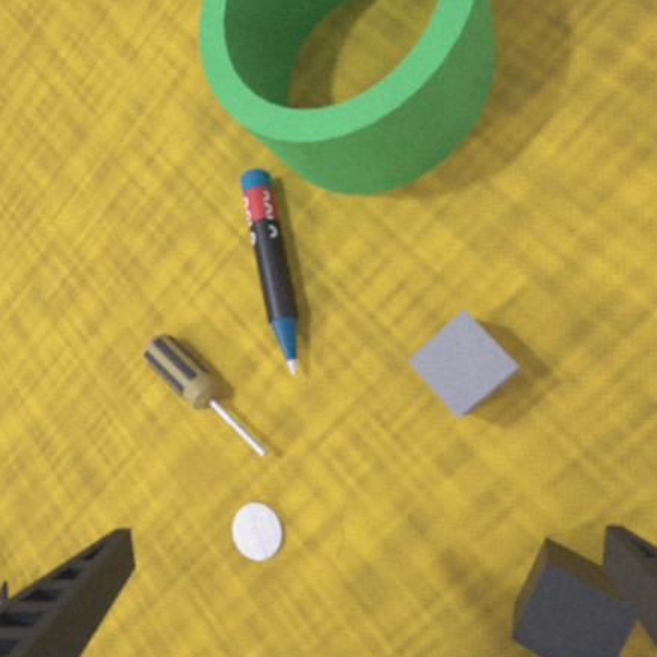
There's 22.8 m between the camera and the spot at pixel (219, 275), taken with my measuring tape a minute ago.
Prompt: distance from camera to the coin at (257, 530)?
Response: about 20.5 centimetres

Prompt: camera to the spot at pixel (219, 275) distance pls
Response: That 22.8 m doesn't fit this picture. I'd estimate 22.8 centimetres.

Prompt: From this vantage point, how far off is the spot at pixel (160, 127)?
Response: about 24.9 centimetres

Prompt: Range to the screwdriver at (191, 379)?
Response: about 21 centimetres

